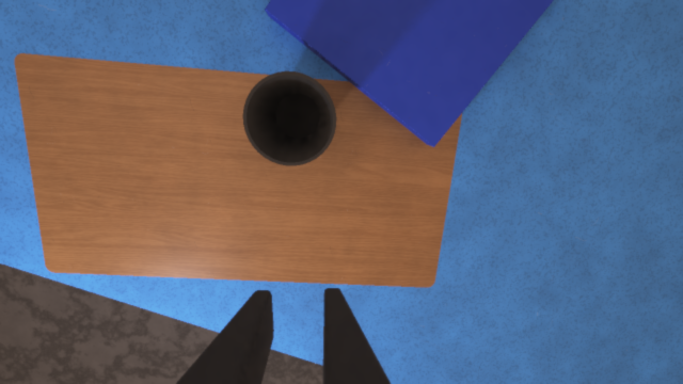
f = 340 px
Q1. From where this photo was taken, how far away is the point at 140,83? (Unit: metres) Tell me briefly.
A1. Depth: 0.376 m.

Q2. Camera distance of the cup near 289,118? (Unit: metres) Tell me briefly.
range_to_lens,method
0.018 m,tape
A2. That 0.018 m doesn't fit this picture. I'd estimate 0.391 m.

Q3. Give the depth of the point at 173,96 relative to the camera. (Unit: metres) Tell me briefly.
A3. I'd say 0.381 m.

